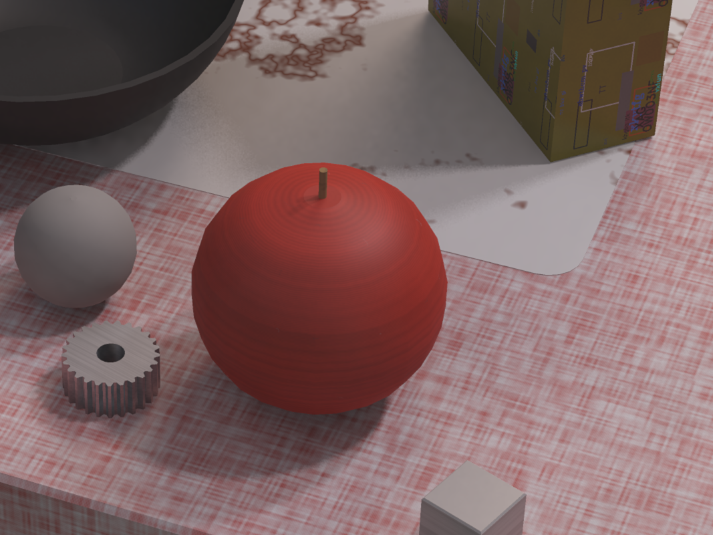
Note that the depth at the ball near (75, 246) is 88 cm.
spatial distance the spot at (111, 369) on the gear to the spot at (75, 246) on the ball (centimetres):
4
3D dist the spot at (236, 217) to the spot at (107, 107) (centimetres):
10
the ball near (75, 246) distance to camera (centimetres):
88
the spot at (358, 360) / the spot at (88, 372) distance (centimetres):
9
